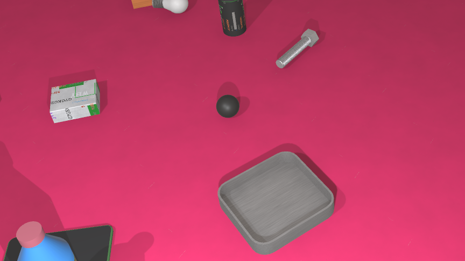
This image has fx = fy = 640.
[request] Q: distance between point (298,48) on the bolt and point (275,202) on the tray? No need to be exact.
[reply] ~38 centimeters
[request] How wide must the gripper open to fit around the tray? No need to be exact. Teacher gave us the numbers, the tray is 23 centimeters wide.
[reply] 23 centimeters
